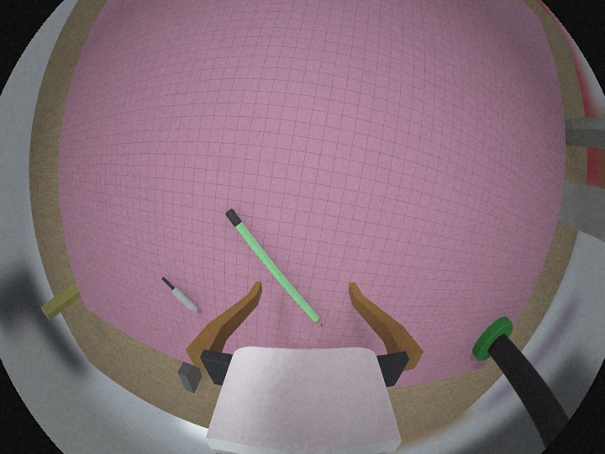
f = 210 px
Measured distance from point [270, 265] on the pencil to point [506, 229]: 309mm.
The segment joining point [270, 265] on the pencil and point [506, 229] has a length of 309mm.
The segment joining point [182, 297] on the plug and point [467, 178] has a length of 351mm.
